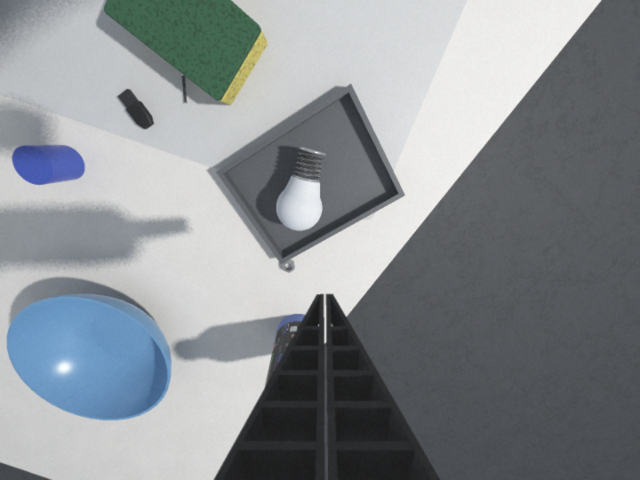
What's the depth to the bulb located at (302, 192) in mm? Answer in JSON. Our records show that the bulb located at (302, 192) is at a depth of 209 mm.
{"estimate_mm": 209}

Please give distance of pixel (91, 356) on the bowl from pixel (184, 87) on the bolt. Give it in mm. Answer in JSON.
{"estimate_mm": 300}

